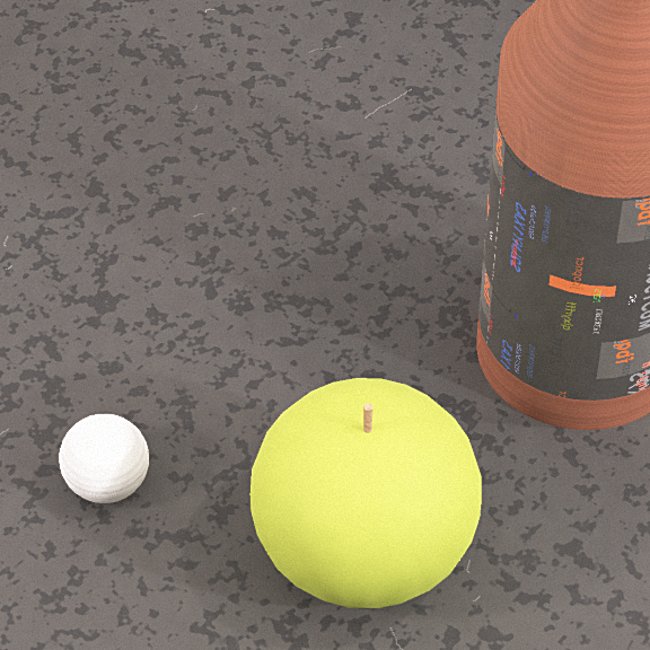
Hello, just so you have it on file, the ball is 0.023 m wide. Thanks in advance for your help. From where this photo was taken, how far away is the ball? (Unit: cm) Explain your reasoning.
Actual span ≈ 2.3 cm (given)
Endpoints: (60, 458), (148, 458)
Apparent span = 148 - 60 = 88 px
Focal length ≈ 2420 px
Distance = focal length * actual span / apparent span = 2420 * 2.3 / 88 = 63.2 cm
